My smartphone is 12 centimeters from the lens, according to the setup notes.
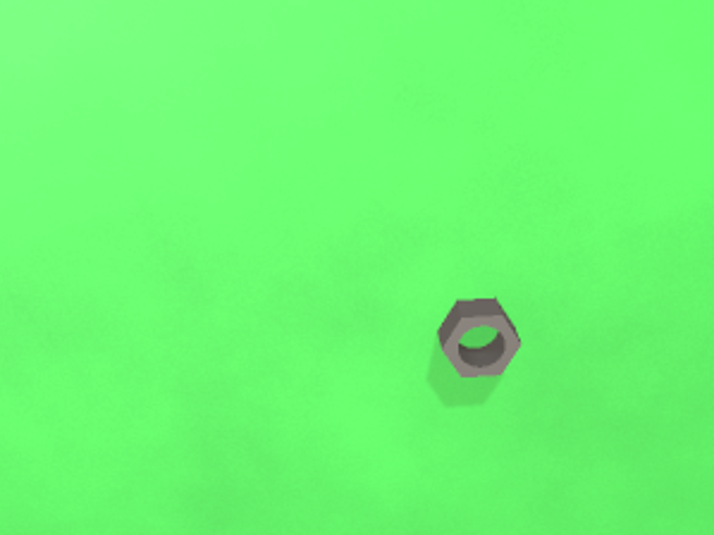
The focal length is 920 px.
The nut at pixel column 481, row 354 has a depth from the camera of 21.7 centimeters.
